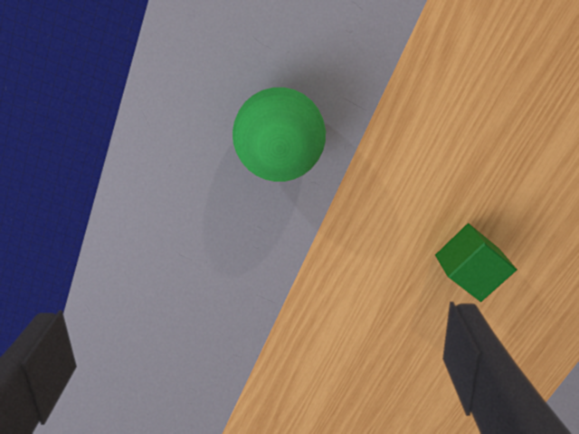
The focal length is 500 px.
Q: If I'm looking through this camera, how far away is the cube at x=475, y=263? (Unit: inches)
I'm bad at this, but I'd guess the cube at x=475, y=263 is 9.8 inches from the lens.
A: 13.3 inches.
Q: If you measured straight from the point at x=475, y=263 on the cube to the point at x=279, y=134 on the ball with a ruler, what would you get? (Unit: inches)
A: 6.4 inches.
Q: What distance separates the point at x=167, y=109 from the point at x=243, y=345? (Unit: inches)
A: 7.7 inches.
